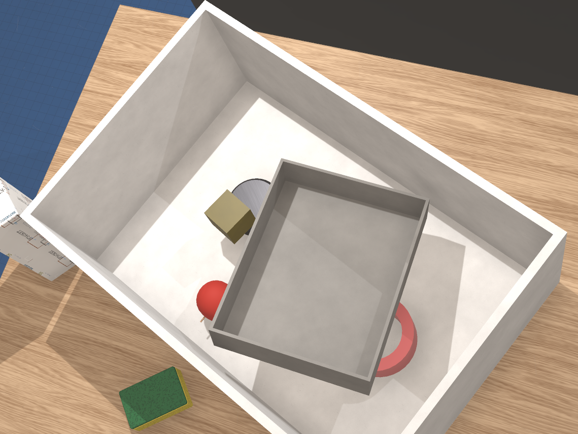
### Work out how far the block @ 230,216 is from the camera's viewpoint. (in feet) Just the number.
4.4

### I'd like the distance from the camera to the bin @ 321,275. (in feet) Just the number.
4.2

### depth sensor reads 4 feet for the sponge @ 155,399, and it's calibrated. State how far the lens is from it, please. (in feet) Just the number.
4

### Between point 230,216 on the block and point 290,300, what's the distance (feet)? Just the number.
0.5

